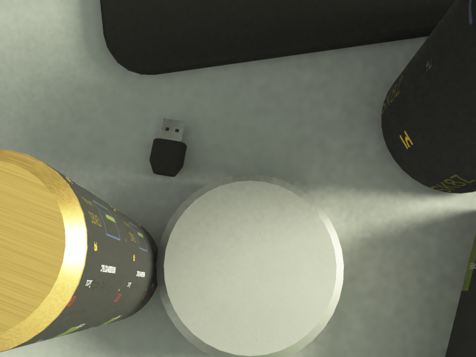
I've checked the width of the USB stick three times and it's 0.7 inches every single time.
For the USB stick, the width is 0.7 inches.
